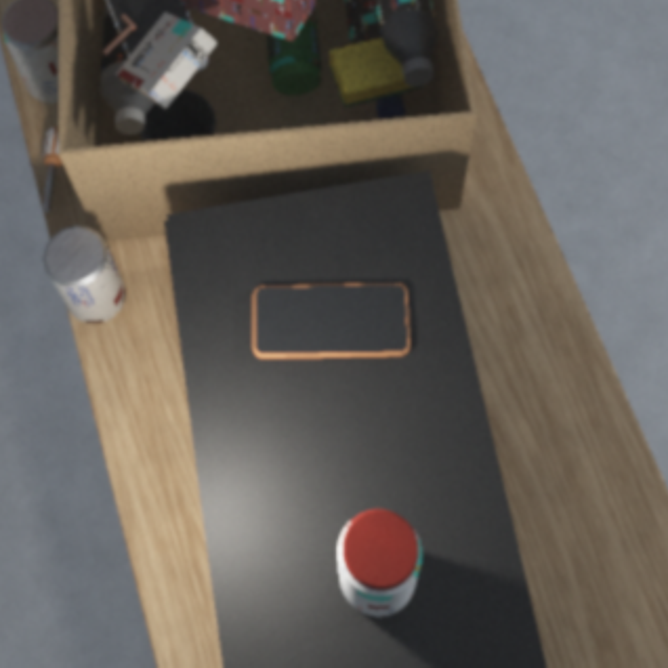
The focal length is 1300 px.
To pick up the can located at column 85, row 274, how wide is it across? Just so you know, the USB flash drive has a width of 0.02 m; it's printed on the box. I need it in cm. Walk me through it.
Distance from the camera ≈ 129.9 cm
Endpoints: (57, 288), (112, 261)
Size in pixels = √((112 - 57)² + (288 - 261)²) = 61 px
Real size = distance from the camera × size in pixels / focal length = 129.9 × 61 / 1300 = 6.1 cm
